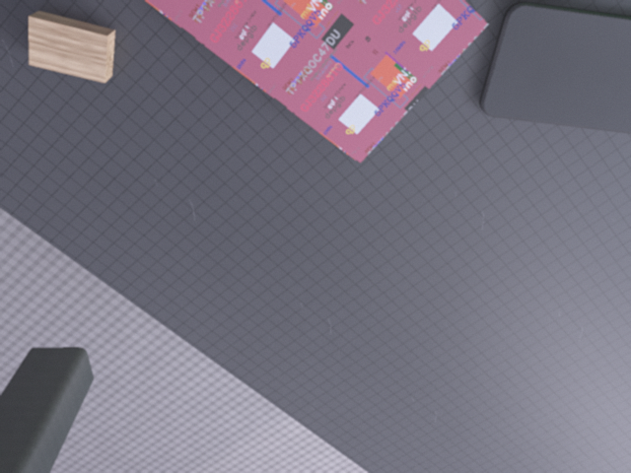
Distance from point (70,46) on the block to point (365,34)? 19.1cm
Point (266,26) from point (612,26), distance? 22.8cm
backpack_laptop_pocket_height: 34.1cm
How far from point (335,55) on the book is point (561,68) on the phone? 15.9cm
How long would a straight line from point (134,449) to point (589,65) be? 191.8cm
